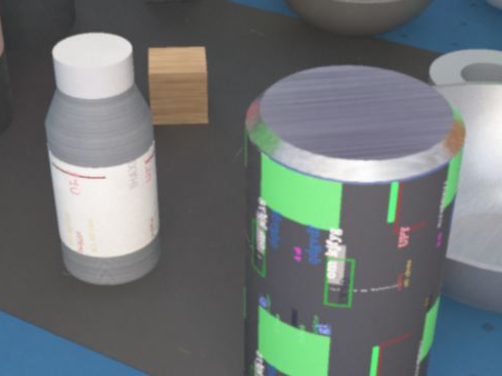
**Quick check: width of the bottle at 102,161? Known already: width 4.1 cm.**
The answer is 4.1 cm.

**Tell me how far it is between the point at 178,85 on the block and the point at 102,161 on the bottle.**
It comes to 14.2 cm.

